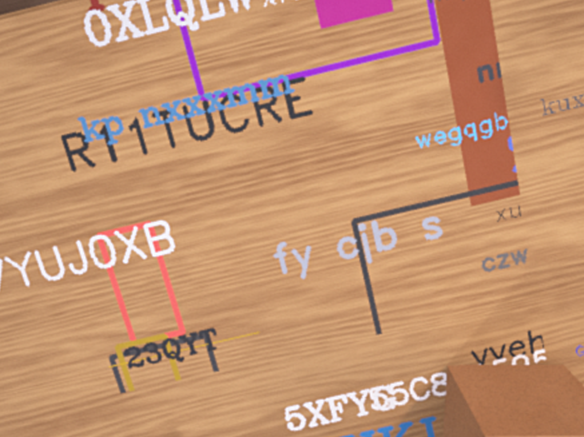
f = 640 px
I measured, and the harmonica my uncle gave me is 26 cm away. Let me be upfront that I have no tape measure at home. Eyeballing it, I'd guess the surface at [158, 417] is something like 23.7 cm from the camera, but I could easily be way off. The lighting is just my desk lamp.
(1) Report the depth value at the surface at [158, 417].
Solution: 26.9 cm
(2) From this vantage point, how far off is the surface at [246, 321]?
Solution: 26 cm
